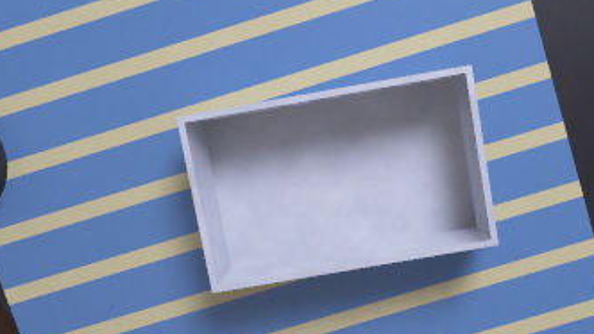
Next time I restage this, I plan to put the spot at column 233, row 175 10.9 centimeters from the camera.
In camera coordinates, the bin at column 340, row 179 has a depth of 44.9 centimeters.
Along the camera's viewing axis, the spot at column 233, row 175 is 45.6 centimeters out.
